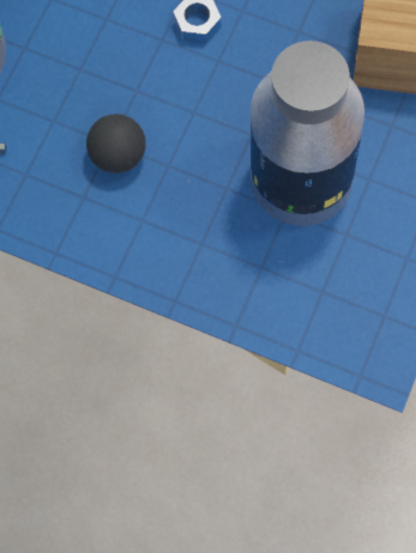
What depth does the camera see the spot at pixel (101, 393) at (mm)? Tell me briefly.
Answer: Around 1472 mm.
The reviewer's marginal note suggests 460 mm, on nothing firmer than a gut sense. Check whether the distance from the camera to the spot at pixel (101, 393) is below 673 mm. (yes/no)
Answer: no
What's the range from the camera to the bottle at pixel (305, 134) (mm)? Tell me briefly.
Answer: Close to 557 mm.
